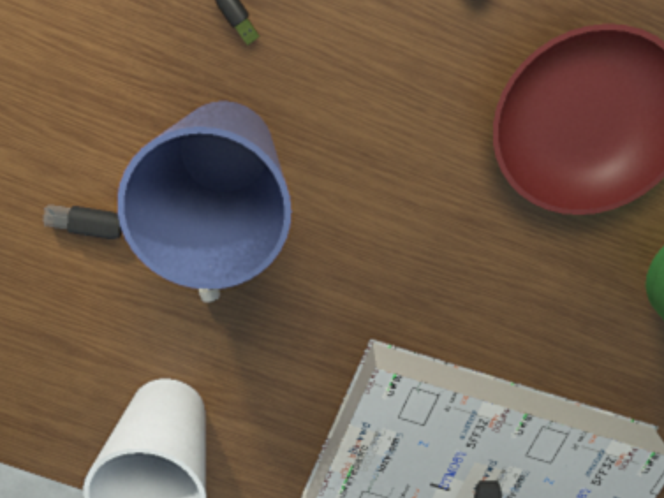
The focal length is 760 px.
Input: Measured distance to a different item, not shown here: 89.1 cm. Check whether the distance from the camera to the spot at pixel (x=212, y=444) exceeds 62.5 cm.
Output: No.
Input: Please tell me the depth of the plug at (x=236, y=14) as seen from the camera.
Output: Roughly 39.8 cm.
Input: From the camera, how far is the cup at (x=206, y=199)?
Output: Roughly 43.5 cm.
